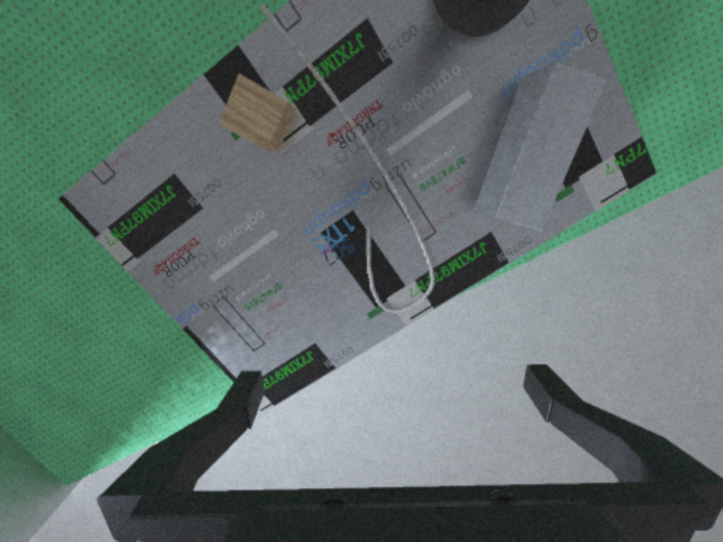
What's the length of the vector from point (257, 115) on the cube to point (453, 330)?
41.5 inches.
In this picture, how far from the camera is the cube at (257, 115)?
11.7 inches.
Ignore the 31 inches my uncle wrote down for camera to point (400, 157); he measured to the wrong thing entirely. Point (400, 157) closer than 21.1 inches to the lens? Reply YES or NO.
YES.
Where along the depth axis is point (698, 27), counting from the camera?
12.5 inches.
